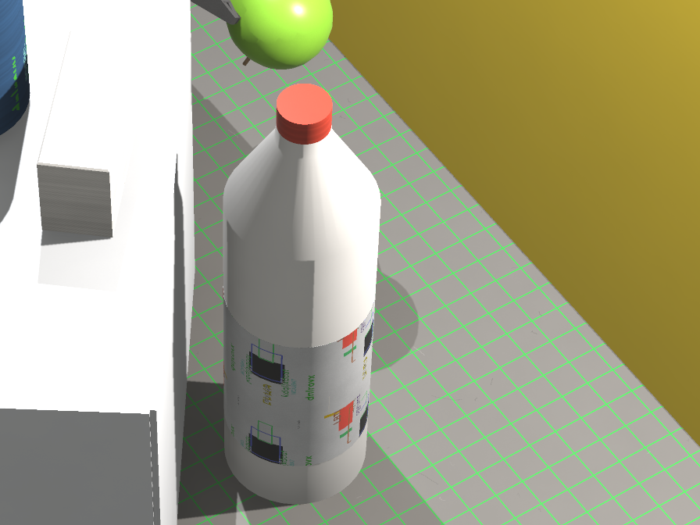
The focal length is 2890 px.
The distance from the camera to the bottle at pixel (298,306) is 1.61 m.
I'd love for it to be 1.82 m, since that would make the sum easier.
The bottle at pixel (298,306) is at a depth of 1.61 m.
